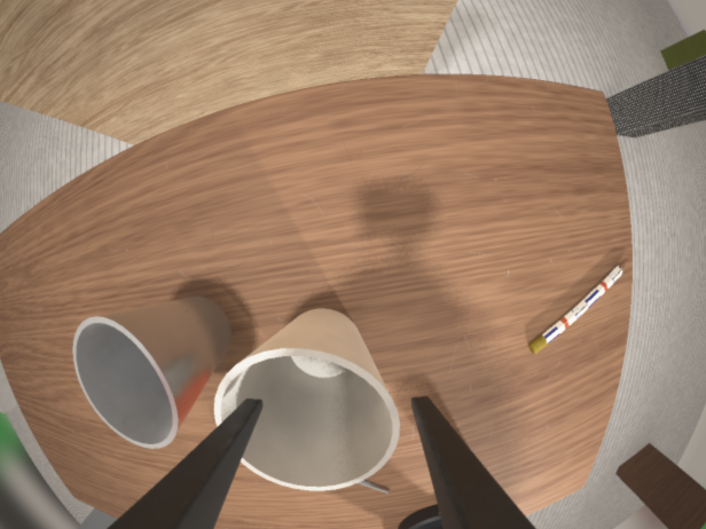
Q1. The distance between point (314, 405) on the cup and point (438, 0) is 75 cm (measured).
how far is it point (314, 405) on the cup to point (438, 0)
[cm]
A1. I get 75 cm.

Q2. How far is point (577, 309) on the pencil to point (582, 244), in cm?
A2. It comes to 6.3 cm.

